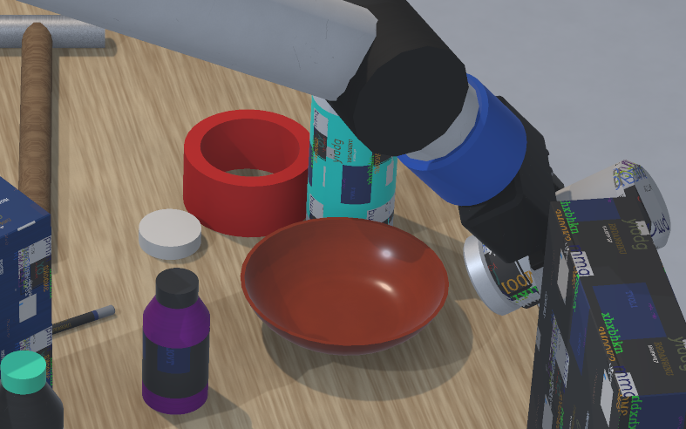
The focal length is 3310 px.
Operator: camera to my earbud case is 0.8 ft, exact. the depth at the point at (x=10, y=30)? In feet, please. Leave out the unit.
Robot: 8.8
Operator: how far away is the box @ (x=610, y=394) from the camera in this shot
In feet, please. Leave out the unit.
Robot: 6.5
